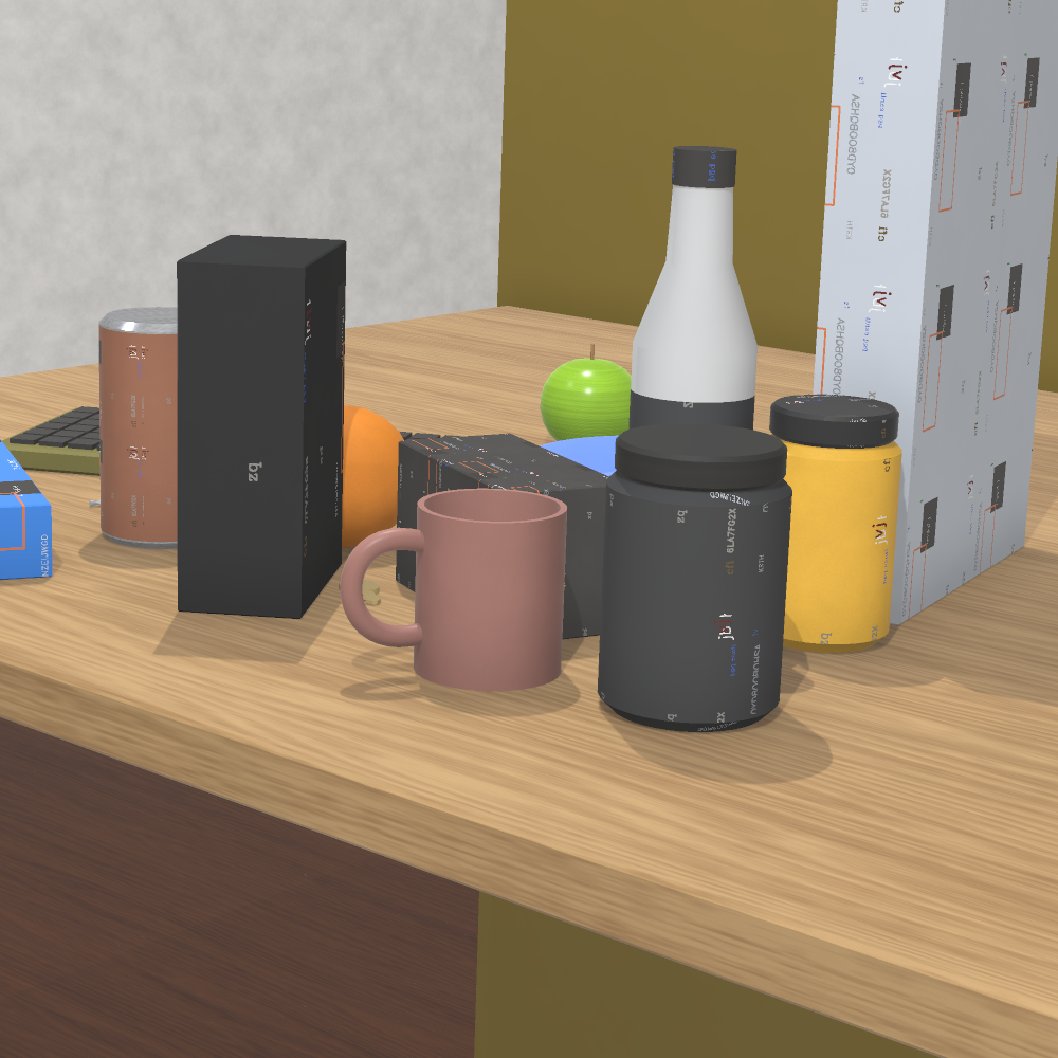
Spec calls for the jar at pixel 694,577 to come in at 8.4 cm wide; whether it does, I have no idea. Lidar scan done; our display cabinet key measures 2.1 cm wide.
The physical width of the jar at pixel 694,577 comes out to 7.8 cm.
